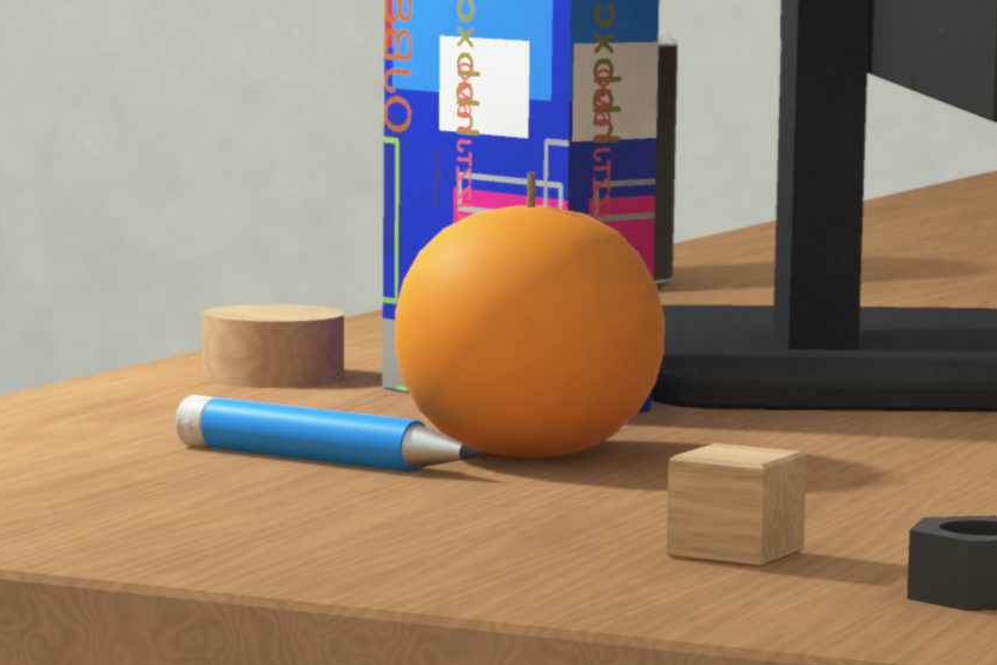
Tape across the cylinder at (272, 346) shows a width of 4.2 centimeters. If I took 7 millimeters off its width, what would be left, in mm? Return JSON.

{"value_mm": 35}

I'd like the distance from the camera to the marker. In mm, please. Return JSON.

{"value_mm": 884}

